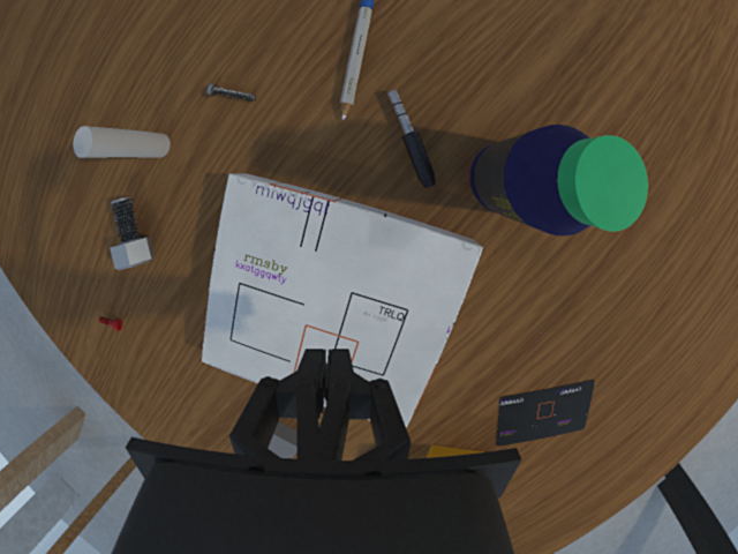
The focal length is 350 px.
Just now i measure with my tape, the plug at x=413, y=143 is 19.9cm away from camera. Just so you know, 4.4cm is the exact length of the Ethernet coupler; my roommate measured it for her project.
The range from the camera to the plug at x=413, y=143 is 19.9cm.
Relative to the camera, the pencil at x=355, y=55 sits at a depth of 18.9cm.
